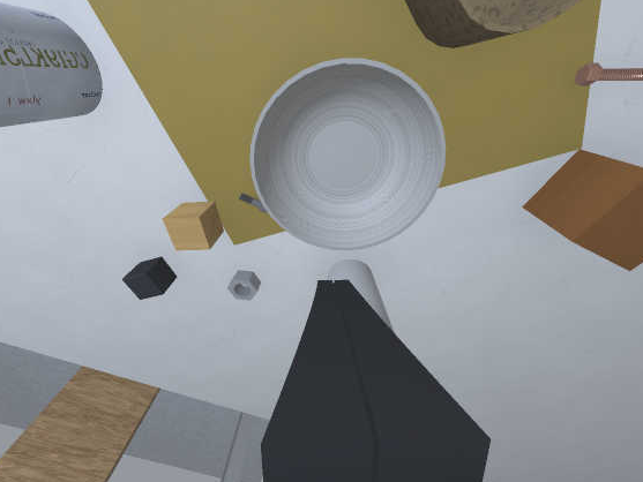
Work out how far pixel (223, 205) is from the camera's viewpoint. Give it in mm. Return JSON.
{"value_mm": 267}
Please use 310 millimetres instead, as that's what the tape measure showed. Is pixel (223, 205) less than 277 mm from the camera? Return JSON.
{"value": false}
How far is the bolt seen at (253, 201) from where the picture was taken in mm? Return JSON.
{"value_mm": 292}
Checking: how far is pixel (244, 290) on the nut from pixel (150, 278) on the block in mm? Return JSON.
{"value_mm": 120}
